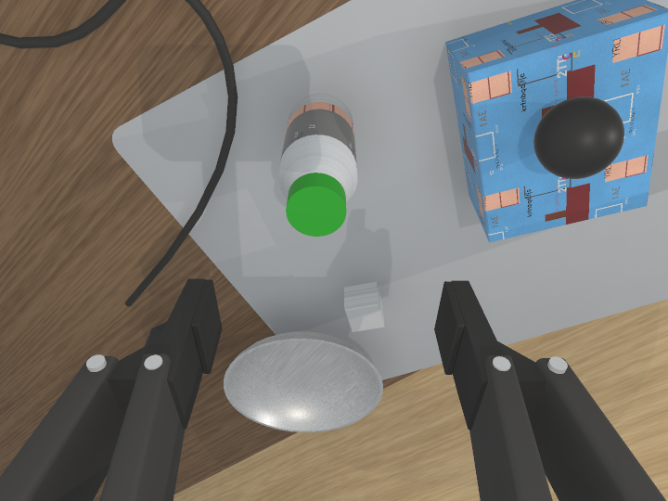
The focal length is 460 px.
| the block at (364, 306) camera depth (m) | 0.38 |
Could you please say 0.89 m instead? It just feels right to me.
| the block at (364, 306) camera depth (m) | 0.38 |
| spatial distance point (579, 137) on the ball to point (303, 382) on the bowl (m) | 0.36 |
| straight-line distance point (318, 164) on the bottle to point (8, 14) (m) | 0.21 |
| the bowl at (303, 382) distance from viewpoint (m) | 0.48 |
